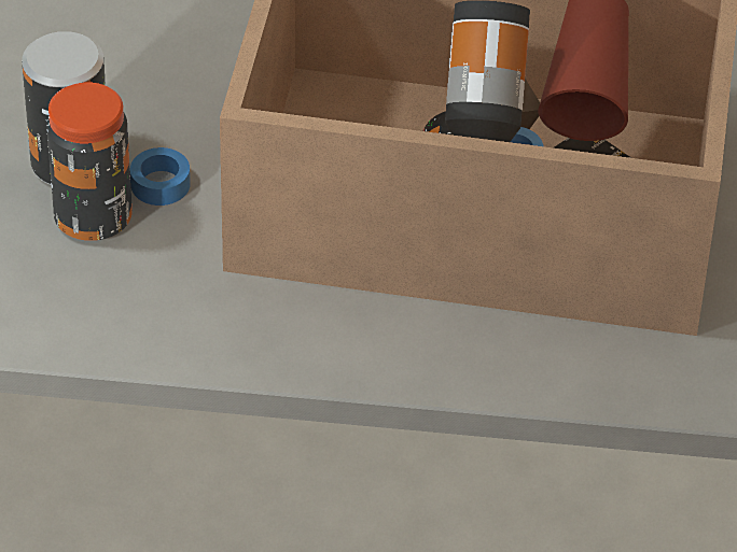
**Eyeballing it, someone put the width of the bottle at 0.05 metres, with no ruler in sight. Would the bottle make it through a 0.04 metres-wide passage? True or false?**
False.

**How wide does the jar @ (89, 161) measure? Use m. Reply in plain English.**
The jar @ (89, 161) has a width of 0.06 metres.

